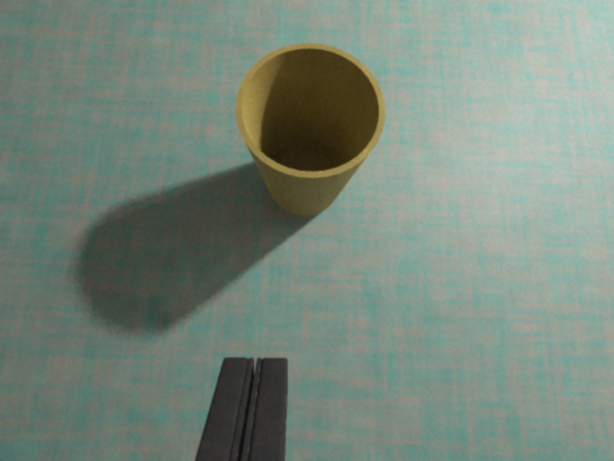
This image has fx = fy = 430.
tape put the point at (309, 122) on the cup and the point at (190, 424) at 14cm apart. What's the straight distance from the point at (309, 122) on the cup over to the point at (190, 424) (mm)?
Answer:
140 millimeters
